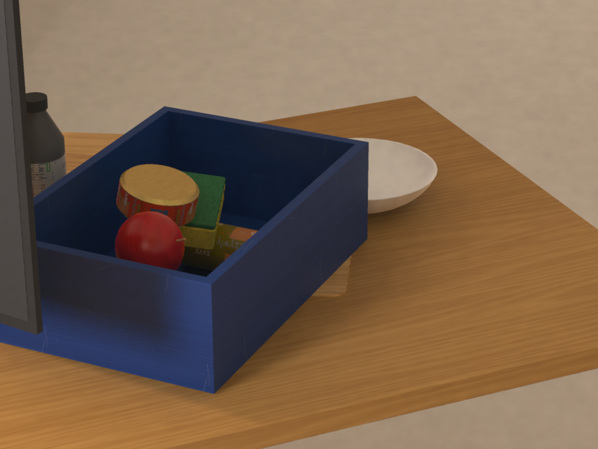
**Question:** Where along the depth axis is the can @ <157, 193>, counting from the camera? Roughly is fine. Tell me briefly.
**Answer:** Around 190 centimetres.

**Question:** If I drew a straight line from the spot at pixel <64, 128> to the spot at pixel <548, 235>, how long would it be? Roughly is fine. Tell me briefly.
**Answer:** About 243 centimetres.

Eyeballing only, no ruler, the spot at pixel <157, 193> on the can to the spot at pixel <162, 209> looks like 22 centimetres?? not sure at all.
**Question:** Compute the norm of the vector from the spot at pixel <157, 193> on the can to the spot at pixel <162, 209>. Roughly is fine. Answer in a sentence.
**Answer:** I get 2 centimetres.

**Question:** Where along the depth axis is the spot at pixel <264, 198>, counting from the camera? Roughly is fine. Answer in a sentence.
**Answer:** That's 210 centimetres.

